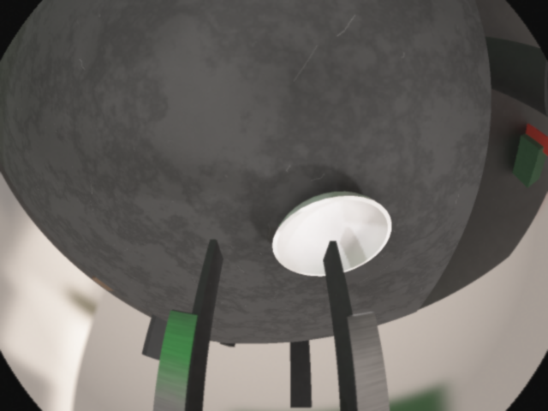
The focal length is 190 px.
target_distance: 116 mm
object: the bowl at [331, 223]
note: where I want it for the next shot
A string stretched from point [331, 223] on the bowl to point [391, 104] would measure 103 mm.
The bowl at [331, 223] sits 156 mm from the camera.
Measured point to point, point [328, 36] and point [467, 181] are 188 mm apart.
